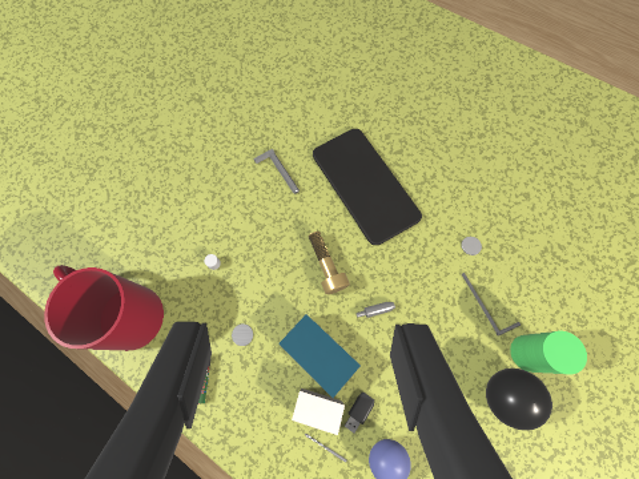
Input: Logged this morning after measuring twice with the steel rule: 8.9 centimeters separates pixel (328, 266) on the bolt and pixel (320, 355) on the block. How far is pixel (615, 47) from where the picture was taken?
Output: 150.5 centimeters.
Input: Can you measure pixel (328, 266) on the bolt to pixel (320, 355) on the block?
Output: 8.9 centimeters.
